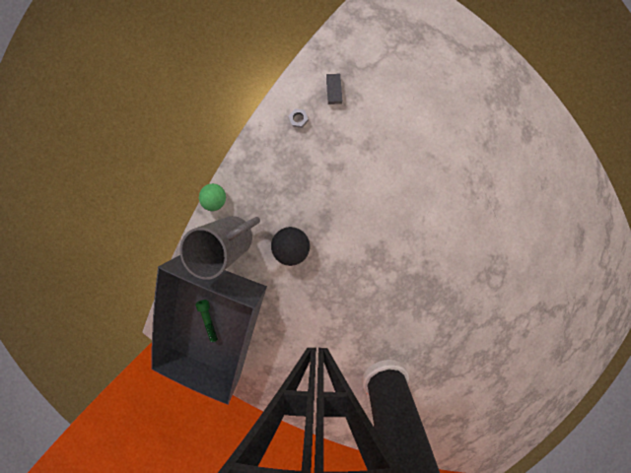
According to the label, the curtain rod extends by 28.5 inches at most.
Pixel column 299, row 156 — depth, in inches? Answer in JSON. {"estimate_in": 15.3}
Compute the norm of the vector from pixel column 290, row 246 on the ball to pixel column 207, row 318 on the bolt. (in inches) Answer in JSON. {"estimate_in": 8.4}
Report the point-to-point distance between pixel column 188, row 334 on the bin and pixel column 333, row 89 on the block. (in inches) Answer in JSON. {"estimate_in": 19.8}
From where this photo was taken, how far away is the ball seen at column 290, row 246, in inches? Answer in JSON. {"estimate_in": 14.1}
